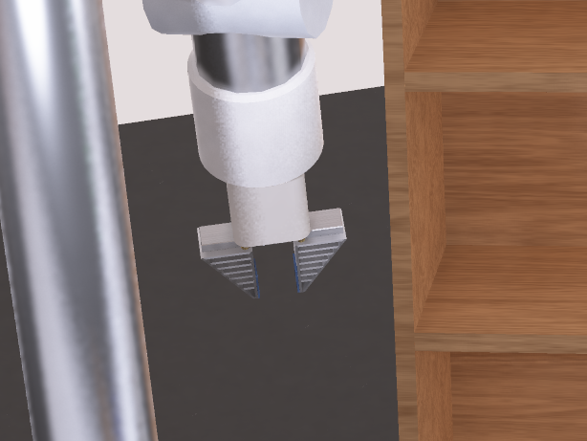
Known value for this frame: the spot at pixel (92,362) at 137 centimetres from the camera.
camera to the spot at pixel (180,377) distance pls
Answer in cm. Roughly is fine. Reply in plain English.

That's 422 centimetres.

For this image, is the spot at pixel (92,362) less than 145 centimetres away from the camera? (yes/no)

yes

